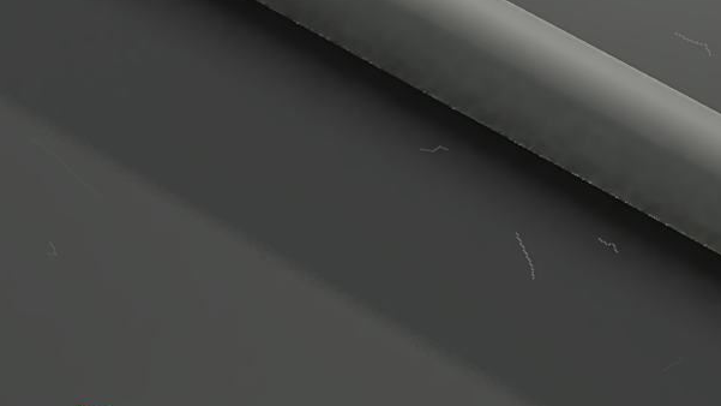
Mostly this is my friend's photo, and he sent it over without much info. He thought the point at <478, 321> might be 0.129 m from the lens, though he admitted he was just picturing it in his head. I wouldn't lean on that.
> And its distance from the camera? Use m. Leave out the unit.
0.357
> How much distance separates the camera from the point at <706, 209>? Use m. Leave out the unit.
0.343
